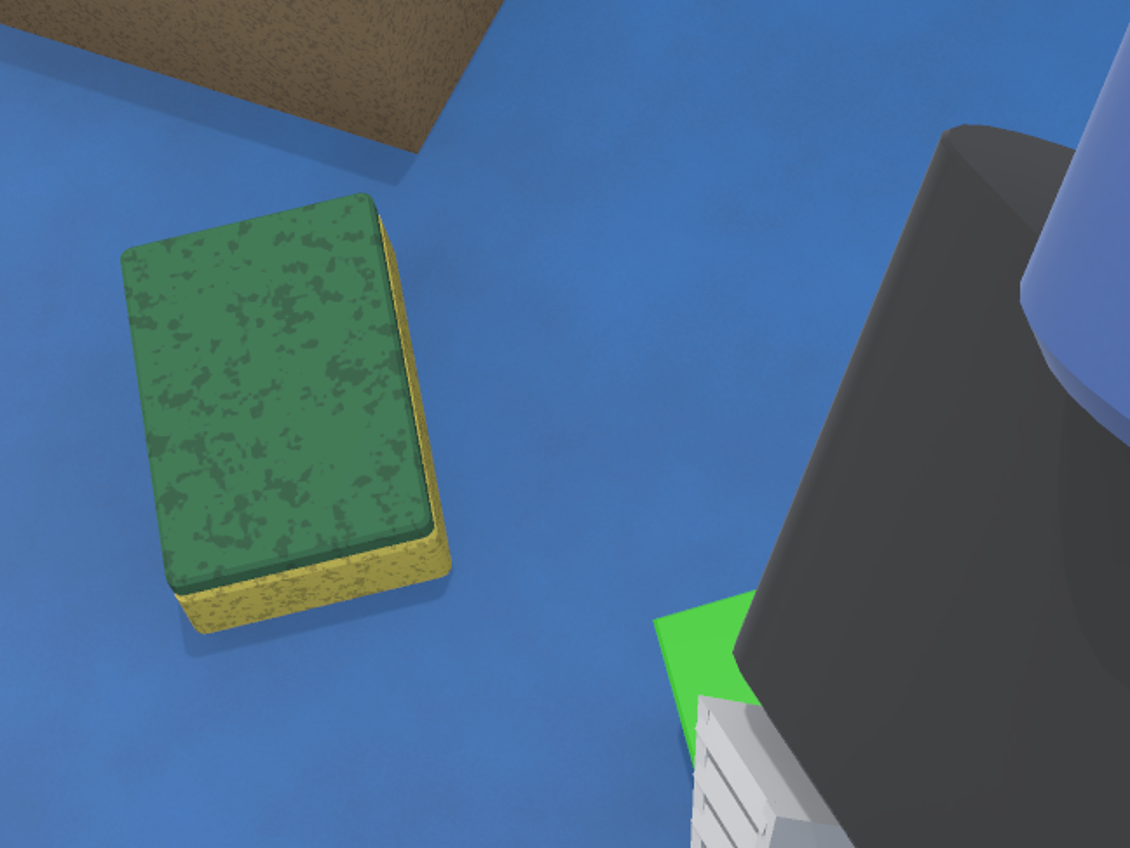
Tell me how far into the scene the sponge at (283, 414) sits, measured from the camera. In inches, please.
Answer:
33 in
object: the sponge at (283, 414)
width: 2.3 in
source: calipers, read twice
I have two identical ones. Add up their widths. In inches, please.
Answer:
4.6 in
